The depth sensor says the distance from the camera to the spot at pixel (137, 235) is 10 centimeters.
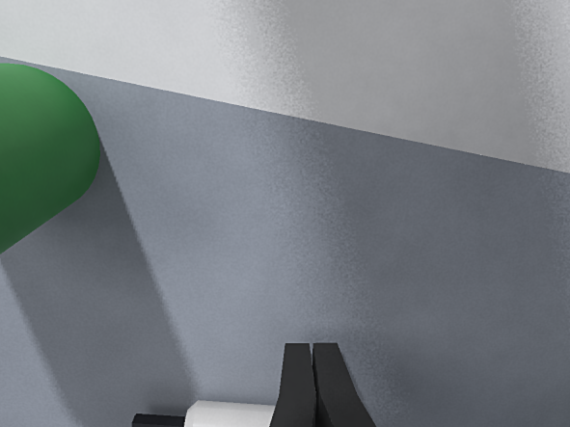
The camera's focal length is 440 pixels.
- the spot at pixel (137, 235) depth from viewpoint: 10 centimeters
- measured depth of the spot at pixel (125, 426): 11.8 centimeters
